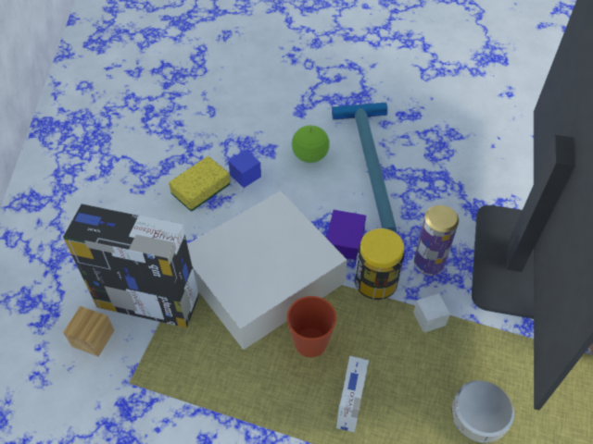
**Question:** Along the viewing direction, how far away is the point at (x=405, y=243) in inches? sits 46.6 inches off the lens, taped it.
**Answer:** 46.6

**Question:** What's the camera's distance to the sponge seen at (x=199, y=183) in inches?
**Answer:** 48.1

